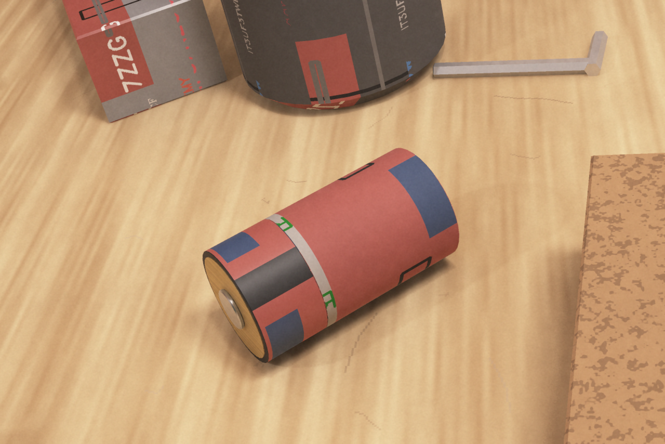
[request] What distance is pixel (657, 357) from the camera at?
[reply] 0.203 m
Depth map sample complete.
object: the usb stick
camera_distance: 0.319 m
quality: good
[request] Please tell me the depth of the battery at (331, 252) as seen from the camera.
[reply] 0.267 m
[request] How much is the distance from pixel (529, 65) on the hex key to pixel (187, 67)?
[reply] 0.128 m
